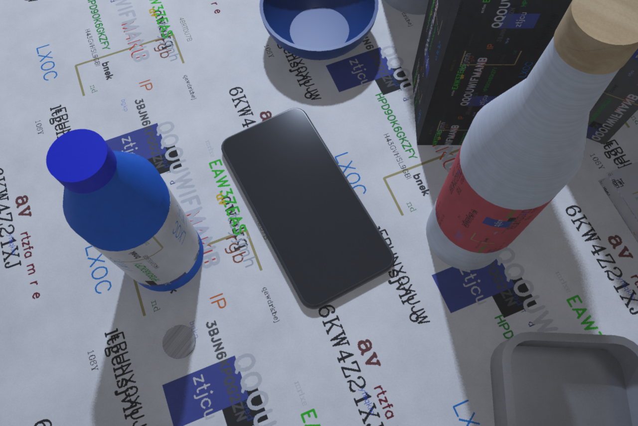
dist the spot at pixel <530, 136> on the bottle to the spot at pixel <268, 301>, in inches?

8.7 inches

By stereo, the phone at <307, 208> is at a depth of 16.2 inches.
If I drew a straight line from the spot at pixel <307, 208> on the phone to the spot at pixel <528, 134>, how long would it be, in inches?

7.8 inches

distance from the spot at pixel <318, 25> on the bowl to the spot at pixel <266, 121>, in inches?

4.5 inches

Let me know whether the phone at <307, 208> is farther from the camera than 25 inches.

No

